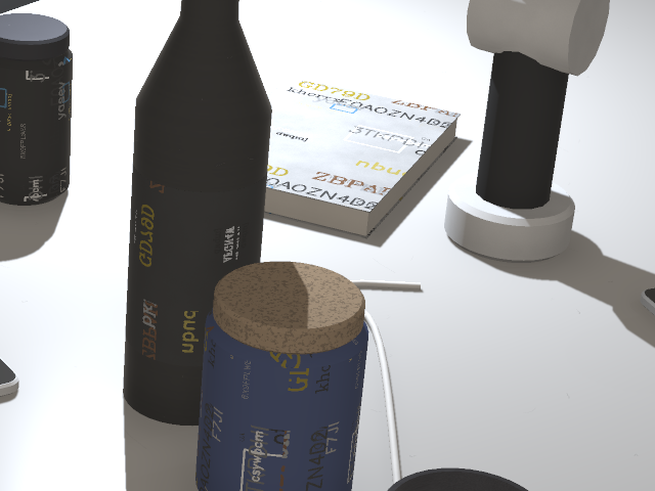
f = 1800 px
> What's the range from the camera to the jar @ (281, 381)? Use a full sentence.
The camera is separated from the jar @ (281, 381) by 36.1 inches.
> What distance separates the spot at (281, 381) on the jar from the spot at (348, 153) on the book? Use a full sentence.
The segment joining the spot at (281, 381) on the jar and the spot at (348, 153) on the book has a length of 19 inches.
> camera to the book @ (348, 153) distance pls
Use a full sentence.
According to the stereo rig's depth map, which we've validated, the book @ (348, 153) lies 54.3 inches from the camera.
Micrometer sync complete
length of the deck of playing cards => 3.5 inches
Measured from the camera, the book @ (348, 153) is 54.3 inches away.
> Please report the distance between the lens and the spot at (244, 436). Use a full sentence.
Along the camera's viewing axis, the spot at (244, 436) is 36.9 inches out.
